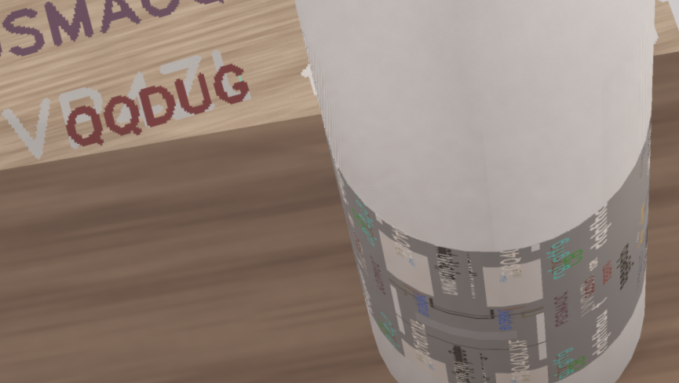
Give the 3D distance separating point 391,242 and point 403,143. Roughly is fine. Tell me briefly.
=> Measured point to point, point 391,242 and point 403,143 are 0.08 m apart.
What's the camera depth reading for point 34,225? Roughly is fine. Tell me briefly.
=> Relative to the camera, point 34,225 sits at a depth of 0.9 m.
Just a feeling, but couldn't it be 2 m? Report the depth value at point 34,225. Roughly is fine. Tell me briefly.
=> Point 34,225 sits 0.9 m from the camera.
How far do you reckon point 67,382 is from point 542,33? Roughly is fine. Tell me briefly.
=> The 3D distance between point 67,382 and point 542,33 comes to 0.3 m.
